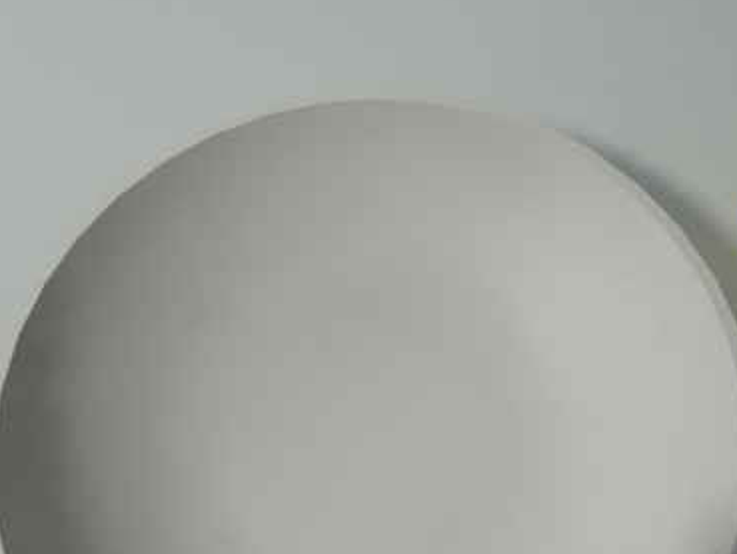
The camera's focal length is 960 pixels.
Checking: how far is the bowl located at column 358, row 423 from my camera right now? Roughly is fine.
0.22 metres
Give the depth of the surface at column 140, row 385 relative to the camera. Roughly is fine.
0.22 metres
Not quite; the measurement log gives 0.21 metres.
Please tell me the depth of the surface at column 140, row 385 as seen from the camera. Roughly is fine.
0.21 metres
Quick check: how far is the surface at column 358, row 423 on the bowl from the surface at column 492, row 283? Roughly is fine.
0.04 metres
